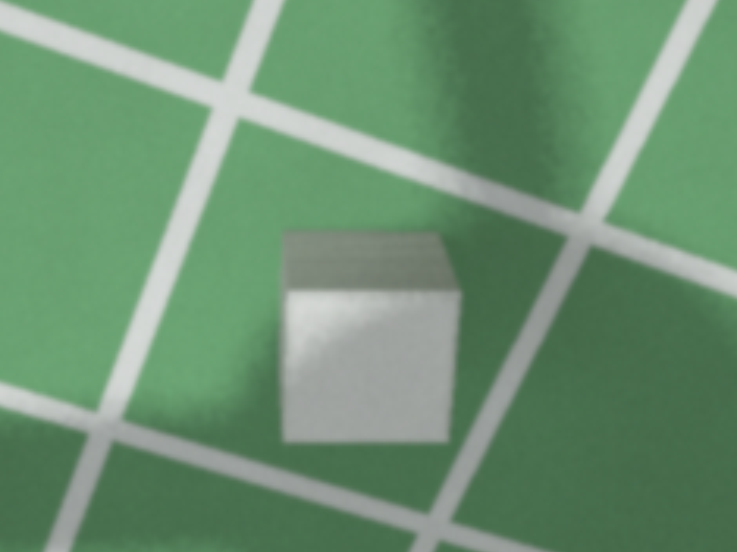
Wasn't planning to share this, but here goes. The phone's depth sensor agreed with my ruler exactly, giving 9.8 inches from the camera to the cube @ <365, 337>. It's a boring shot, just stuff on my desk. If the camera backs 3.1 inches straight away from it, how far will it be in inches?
12.9

